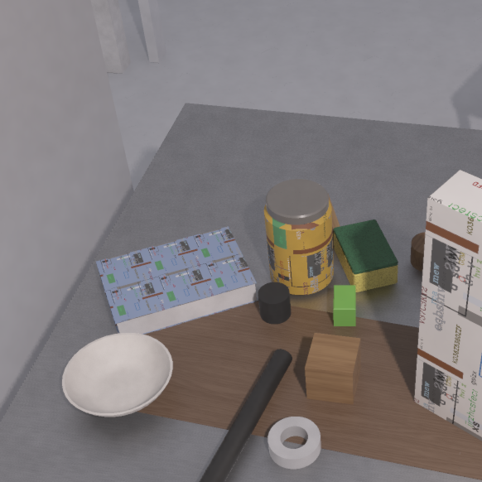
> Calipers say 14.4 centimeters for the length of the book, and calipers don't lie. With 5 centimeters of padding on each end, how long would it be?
24.4 centimeters
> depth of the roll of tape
74.8 centimeters
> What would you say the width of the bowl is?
9.8 centimeters
